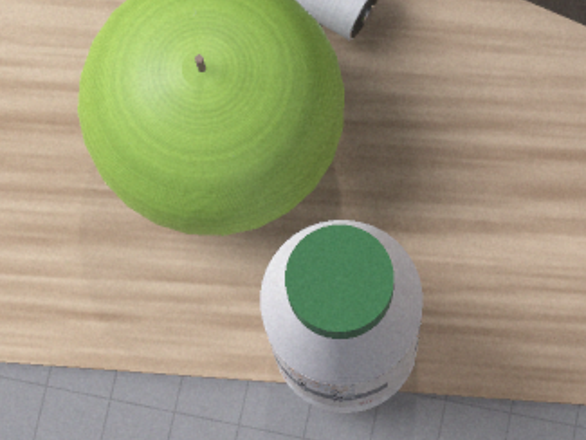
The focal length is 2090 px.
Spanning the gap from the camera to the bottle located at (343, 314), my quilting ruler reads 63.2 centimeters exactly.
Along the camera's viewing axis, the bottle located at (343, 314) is 63.2 centimeters out.
